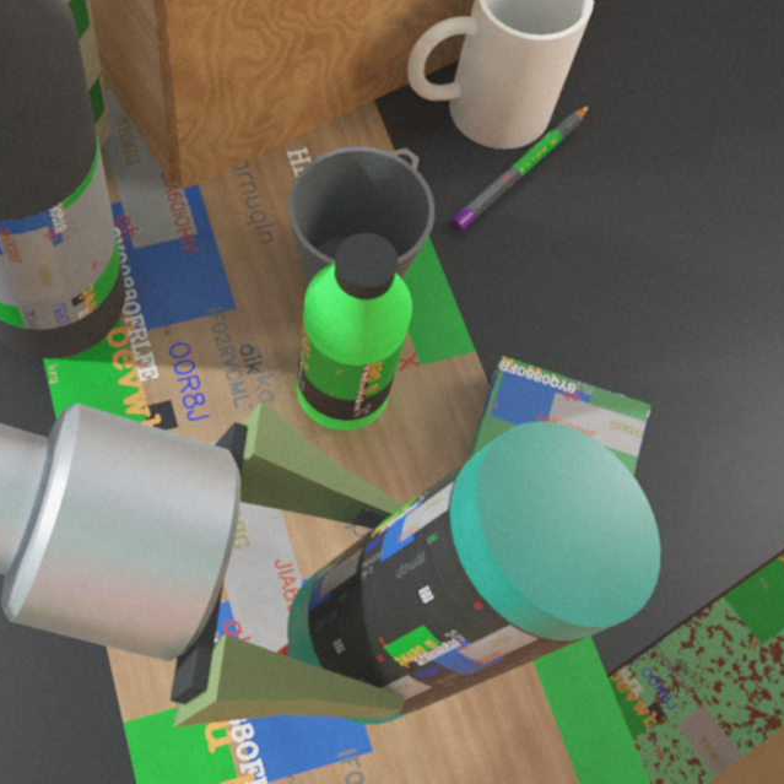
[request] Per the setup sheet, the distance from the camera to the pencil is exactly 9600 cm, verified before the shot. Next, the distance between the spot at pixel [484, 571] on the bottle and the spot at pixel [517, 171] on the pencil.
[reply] about 45.7 cm
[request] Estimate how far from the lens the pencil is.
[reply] 9600 cm can't be right. It looks like about 74.4 cm.
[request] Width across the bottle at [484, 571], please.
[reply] about 6.1 cm
